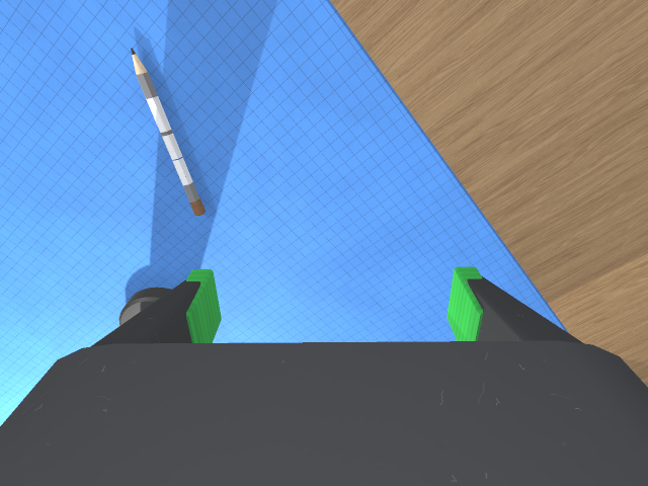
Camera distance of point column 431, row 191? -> 36.4 centimetres.
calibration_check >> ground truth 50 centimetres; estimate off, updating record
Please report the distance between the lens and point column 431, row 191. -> 50 centimetres.
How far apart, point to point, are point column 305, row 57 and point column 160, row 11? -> 15.5 centimetres.
